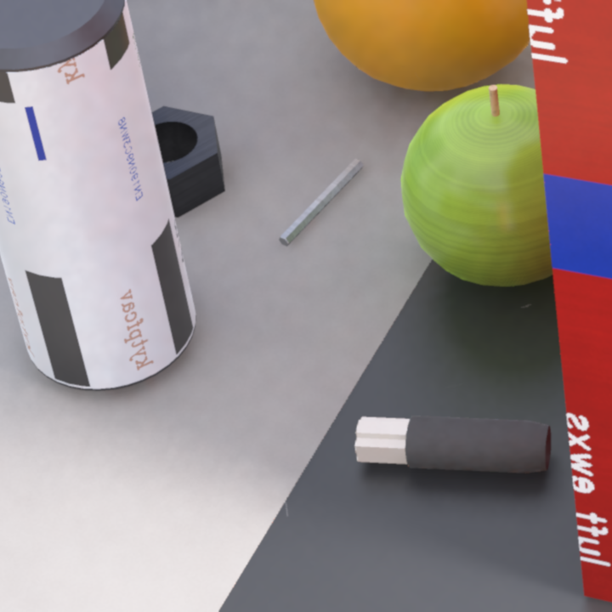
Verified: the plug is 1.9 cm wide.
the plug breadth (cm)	1.9
